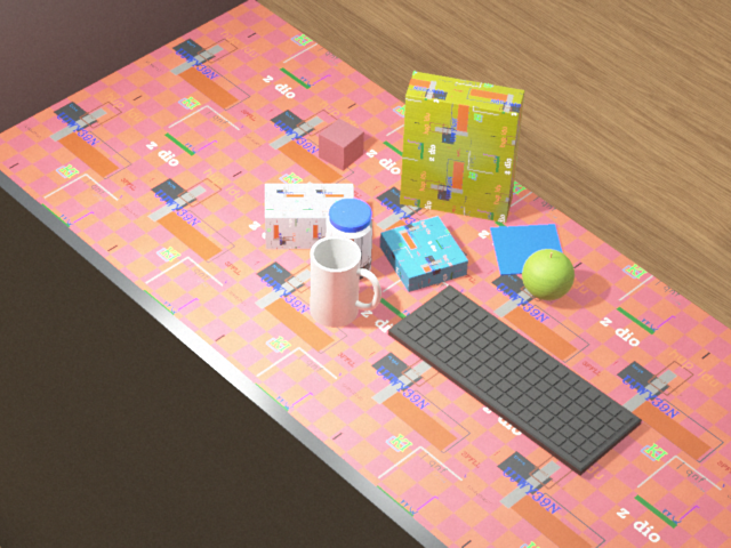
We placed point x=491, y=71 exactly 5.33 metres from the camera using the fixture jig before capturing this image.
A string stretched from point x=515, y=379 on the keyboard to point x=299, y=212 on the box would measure 0.5 metres.
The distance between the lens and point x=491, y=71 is 5.33 metres.
